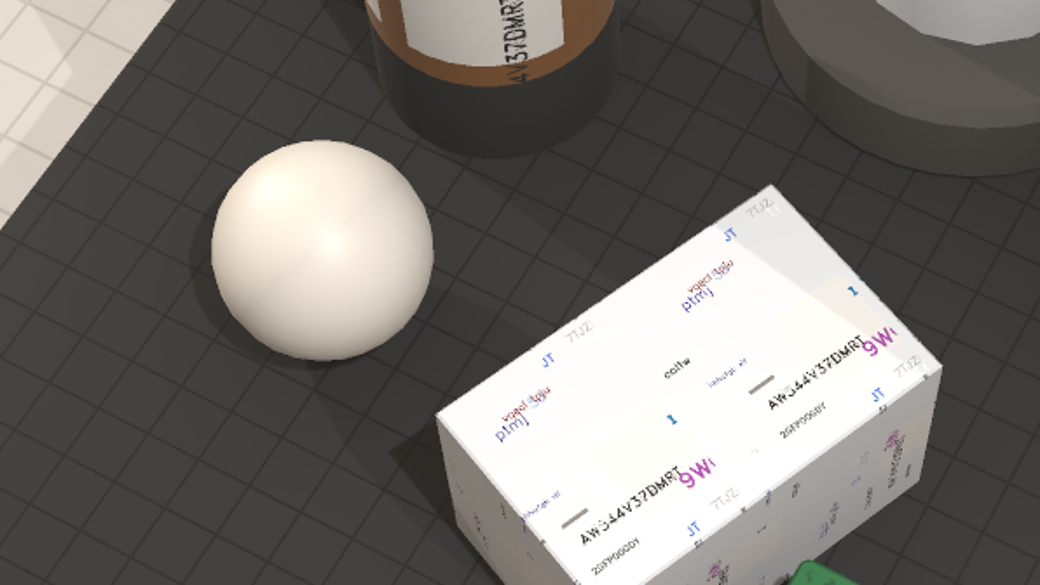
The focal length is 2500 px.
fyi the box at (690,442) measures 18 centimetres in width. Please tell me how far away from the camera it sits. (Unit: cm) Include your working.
Physical span ≈ 18.0 cm (given)
Endpoints: (501, 578), (879, 297)
Span in pixels = √((879 - 501)² + (578 - 297)²) = 471 px
Depth = focal length × physical span / span in pixels = 2500 × 18.0 / 471 = 95.5 cm
